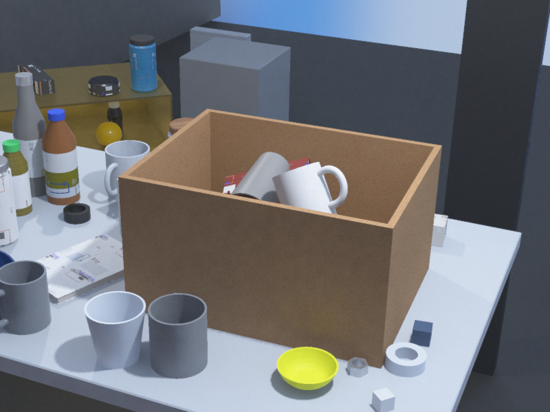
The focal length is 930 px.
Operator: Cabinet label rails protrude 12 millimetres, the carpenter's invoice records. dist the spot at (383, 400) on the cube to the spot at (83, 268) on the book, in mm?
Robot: 560
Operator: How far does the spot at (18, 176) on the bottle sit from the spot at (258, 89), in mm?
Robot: 2298
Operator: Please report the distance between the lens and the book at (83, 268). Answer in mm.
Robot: 1498
